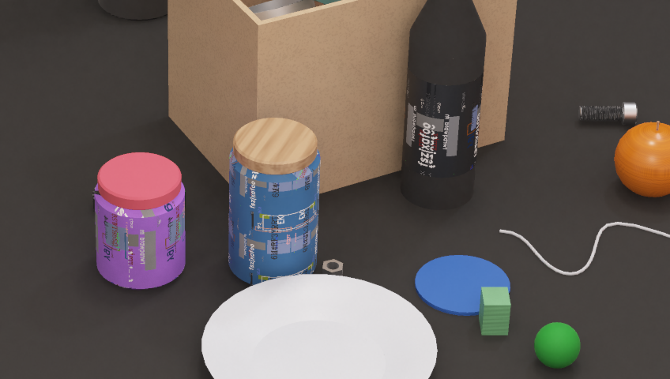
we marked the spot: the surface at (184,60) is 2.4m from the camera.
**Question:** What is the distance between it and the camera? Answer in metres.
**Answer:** The z-distance from the camera to the surface at (184,60) is 2.4m.

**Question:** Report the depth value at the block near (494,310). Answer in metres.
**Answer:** Relative to the camera, the block near (494,310) sits at a depth of 2.2m.

